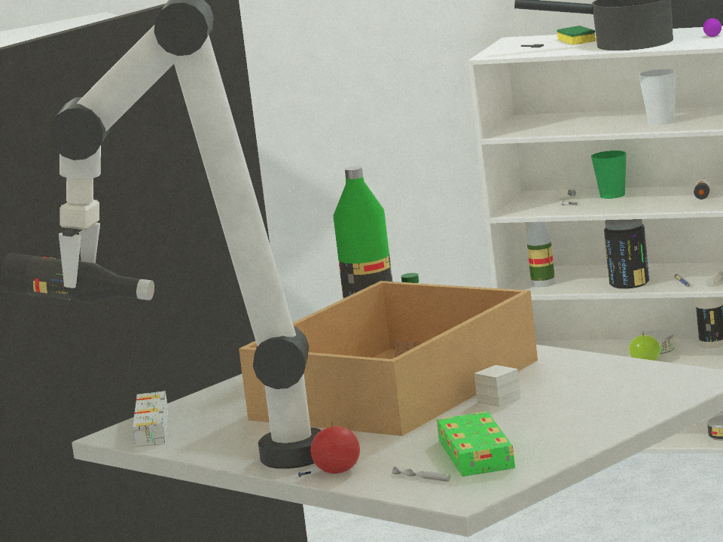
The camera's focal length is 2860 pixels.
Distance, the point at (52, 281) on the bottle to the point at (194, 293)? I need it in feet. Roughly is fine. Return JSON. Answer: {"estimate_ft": 3}
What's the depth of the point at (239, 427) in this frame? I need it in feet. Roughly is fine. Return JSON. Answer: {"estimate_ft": 15}
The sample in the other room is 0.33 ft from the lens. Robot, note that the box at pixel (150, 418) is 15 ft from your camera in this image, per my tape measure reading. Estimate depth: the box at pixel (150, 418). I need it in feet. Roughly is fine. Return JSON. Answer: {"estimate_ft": 15}
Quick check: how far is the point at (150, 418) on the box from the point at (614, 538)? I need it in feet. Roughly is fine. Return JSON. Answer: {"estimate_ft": 5}
